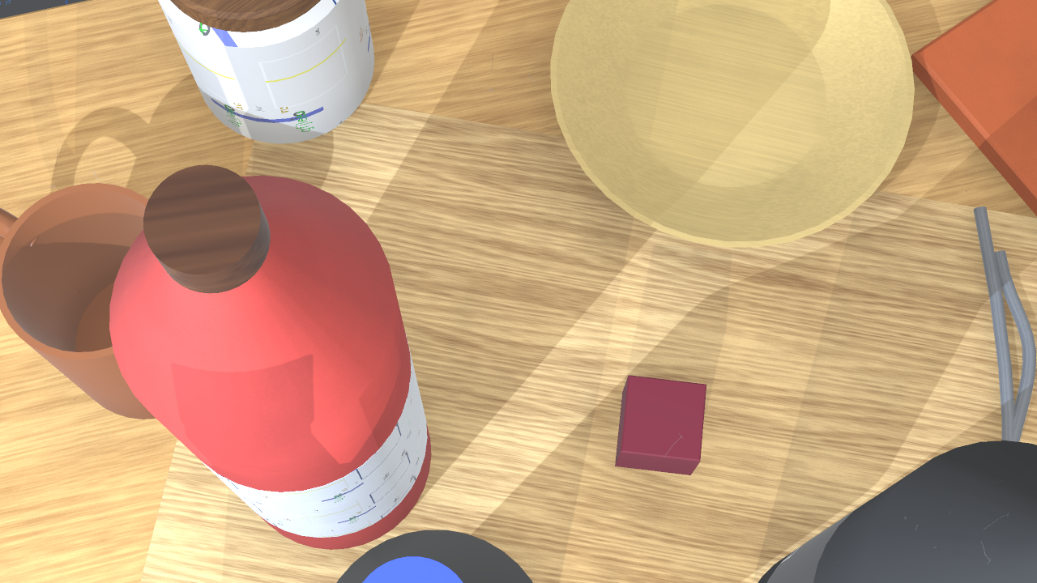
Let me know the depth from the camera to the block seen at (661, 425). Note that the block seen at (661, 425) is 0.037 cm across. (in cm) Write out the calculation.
0.037 cm can't be right, so I'll go by the picture.
True size ≈ 3.7 cm
Opposite edges: (619, 420), (702, 430)
Size in pixels = √((702 - 619)² + (430 - 420)²) = 84 px
Focal length ≈ 1440 px
Depth = focal length × true size / size in pixels = 1440 × 3.7 / 84 = 63.4 cm
